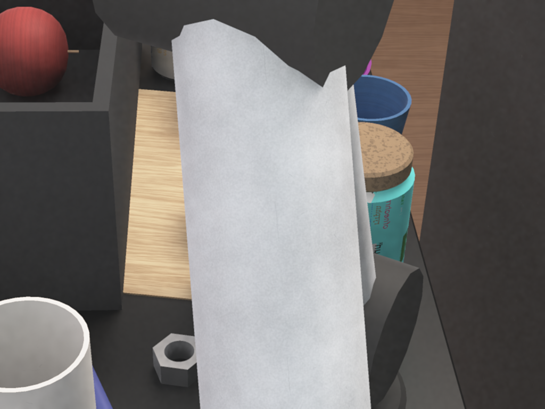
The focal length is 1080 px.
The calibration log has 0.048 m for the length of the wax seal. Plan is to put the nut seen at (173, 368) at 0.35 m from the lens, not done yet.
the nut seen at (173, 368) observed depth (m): 0.722
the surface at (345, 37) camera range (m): 0.398
